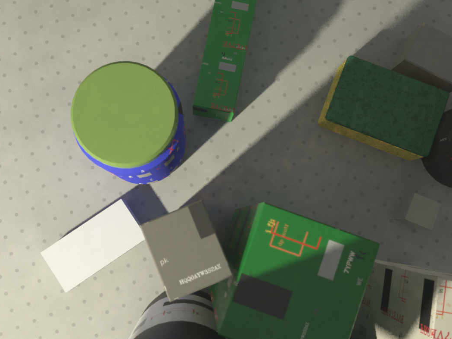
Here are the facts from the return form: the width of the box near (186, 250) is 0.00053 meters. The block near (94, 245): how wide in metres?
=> About 0.042 meters
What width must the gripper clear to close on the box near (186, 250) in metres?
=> That 0.00053 meters doesn't fit this picture. I'd estimate 0.037 meters.
